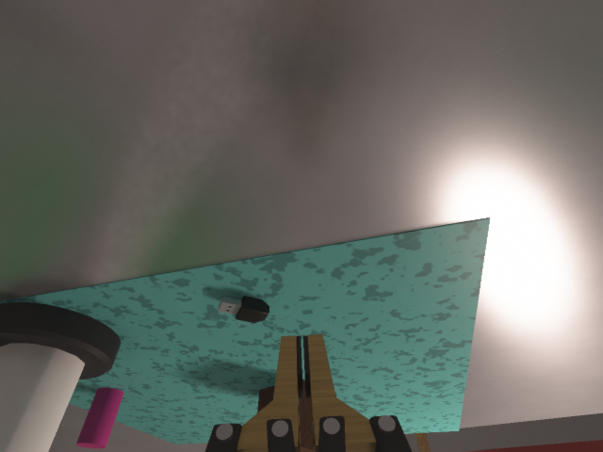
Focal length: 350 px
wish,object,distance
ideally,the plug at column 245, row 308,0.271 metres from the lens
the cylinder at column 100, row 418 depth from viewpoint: 0.337 metres
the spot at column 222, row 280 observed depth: 0.206 metres
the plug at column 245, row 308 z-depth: 0.213 metres
